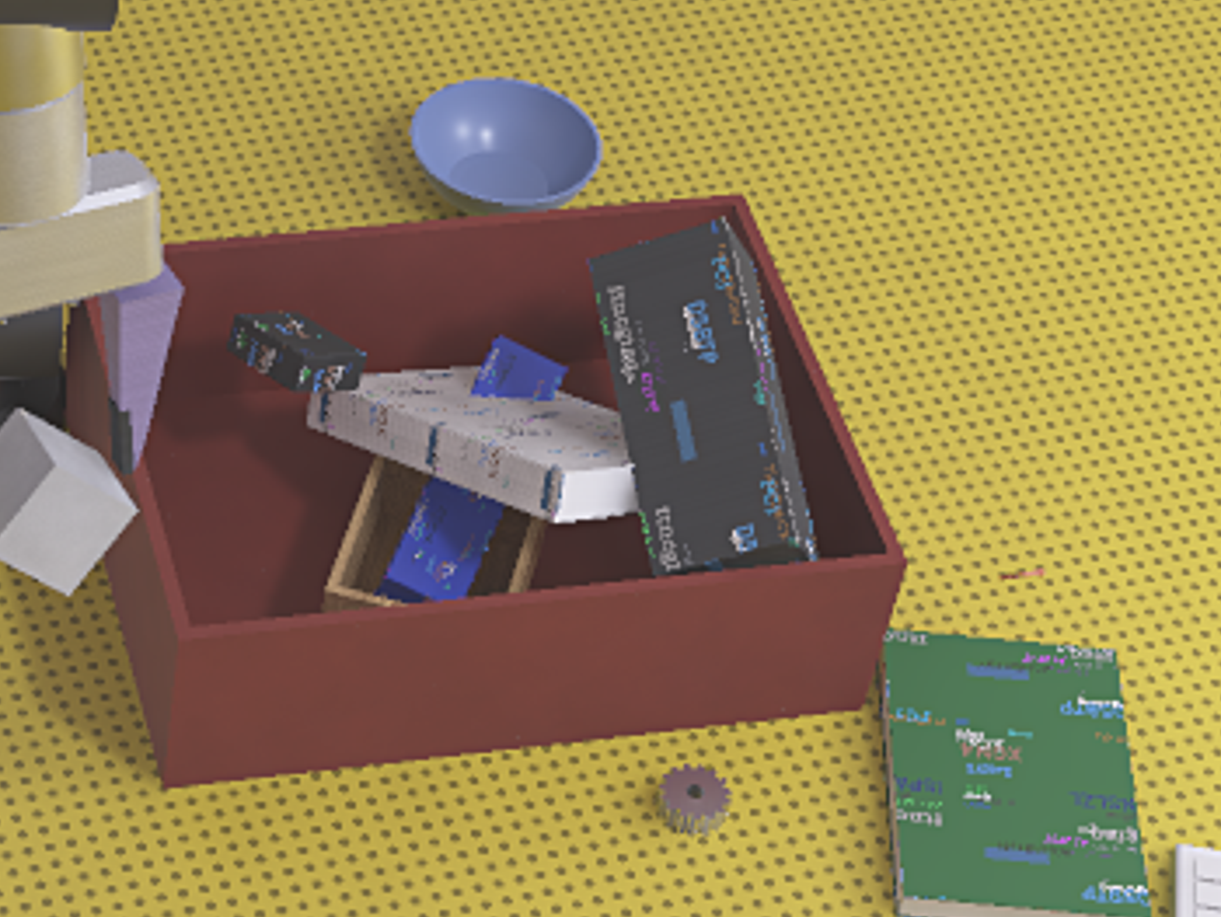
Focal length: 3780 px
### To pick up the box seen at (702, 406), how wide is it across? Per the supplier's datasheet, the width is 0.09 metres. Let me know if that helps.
0.09 metres.

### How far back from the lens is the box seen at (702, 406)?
~2.14 metres.

